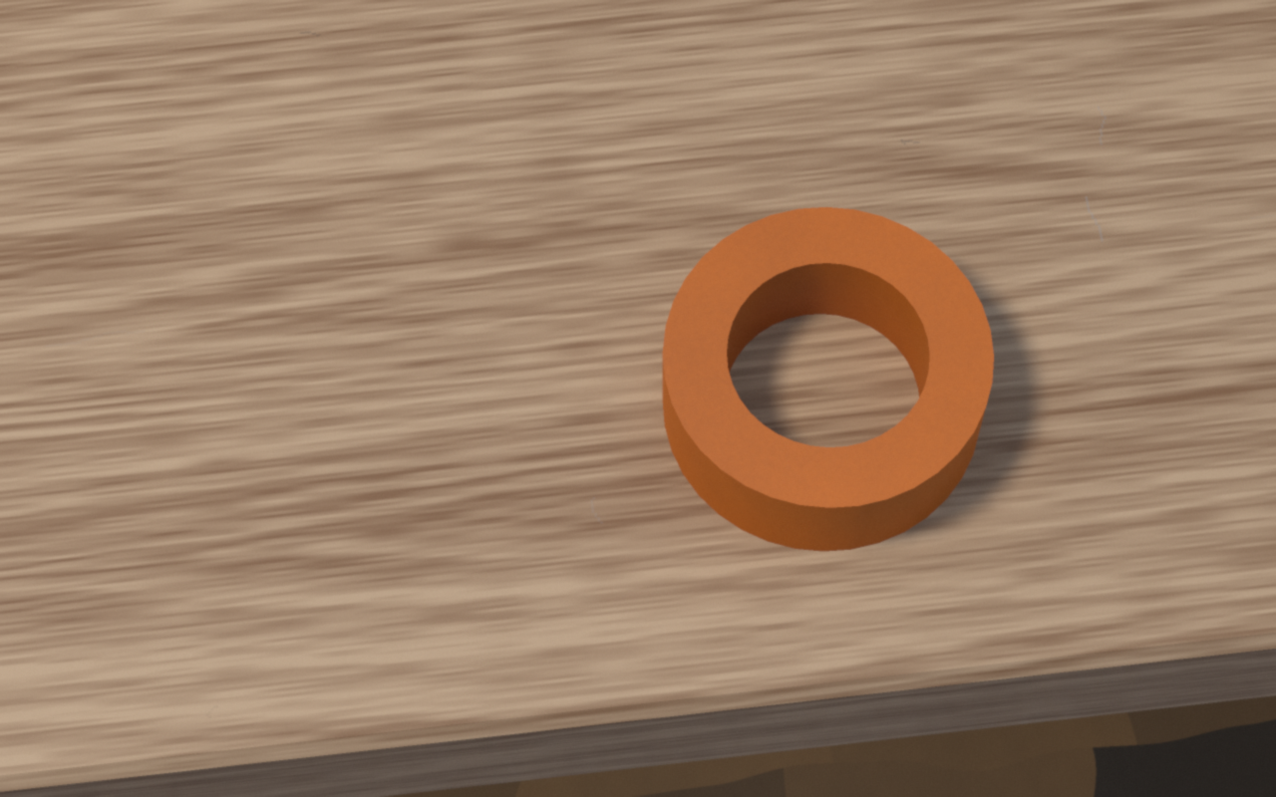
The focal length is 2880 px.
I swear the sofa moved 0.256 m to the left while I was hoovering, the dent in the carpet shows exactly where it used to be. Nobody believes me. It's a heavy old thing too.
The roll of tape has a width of 0.051 m.
